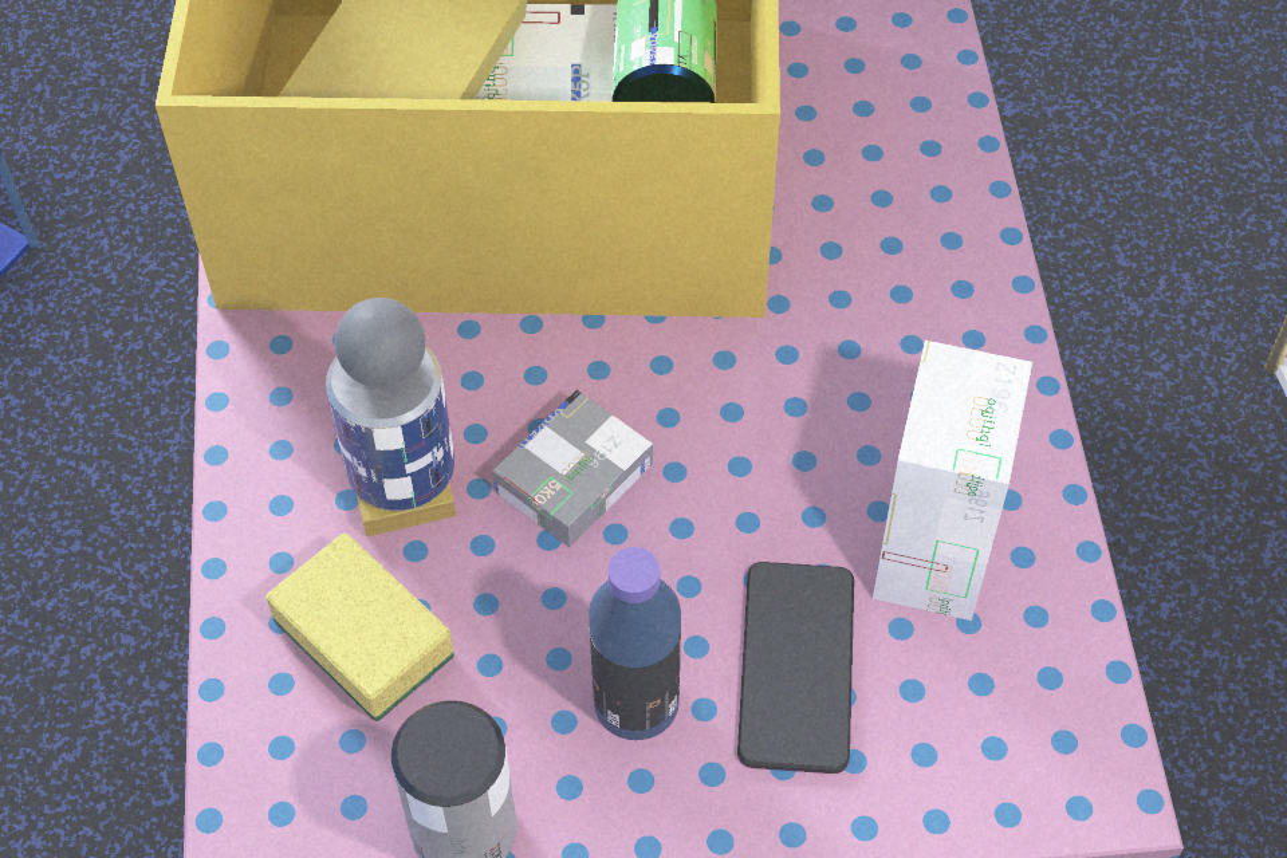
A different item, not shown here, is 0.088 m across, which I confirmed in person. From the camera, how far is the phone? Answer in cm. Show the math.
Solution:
True size ≈ 7.0 cm
Edges: (743, 664), (852, 670)
Apparent size = √((852 - 743)² + (670 - 664)²) = 109 px
Focal length ≈ 2070 px
Depth = focal length · true size / apparent size = 2070 · 7.0 / 109 = 132.9 cm
